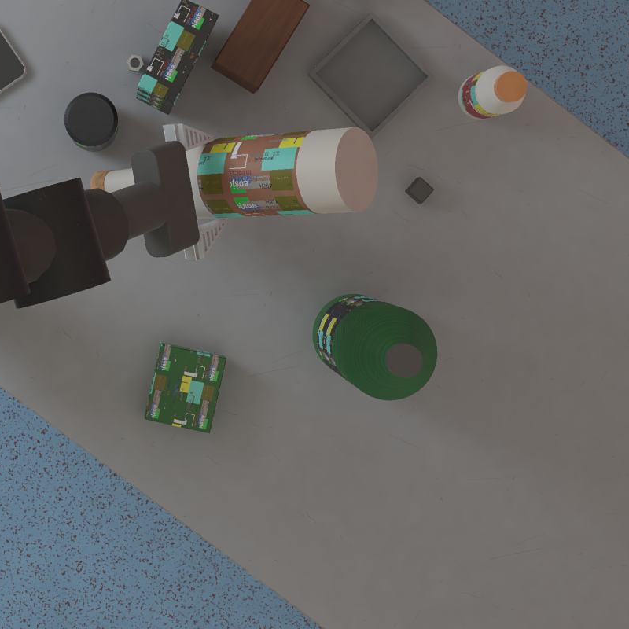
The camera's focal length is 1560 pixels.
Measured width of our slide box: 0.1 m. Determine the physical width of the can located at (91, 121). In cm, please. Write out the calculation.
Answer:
Distance ≈ 153.6 cm
Edge pixels: (64, 121), (117, 121)
Apparent size = 117 - 64 = 53 px
Real size = distance · apparent size / focal length = 153.6 · 53 / 1560 = 5.2 cm
